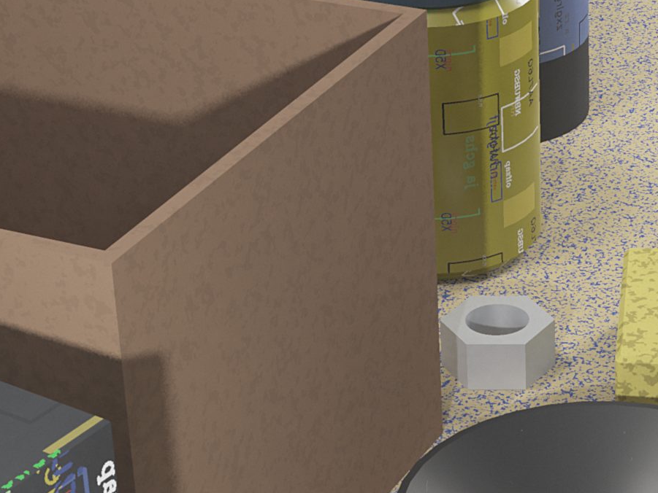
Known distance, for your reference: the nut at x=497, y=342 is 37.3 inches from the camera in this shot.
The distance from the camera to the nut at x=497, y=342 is 37.3 inches.
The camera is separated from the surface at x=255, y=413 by 31.2 inches.
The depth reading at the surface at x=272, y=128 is 30.4 inches.
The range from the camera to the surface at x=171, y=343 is 29 inches.
